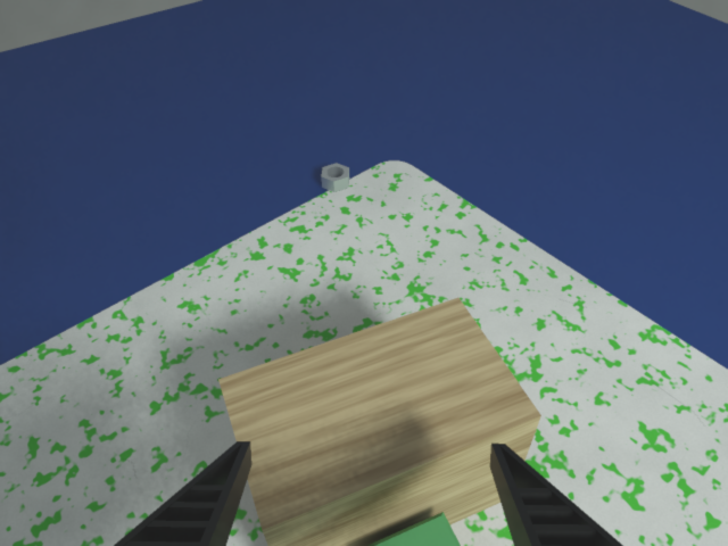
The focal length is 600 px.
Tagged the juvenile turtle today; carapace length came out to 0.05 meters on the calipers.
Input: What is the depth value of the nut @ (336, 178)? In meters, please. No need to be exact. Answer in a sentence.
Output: Seen from the camera, the nut @ (336, 178) lies at a depth of 0.36 meters.
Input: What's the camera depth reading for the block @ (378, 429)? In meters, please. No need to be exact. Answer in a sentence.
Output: The camera is separated from the block @ (378, 429) by 0.18 meters.
